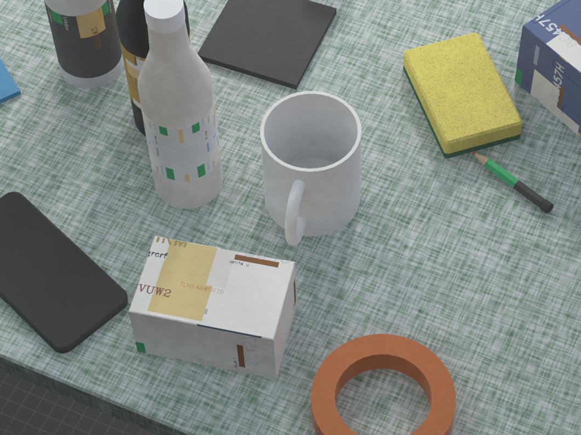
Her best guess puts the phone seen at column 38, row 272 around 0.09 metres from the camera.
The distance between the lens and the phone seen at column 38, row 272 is 1.29 metres.
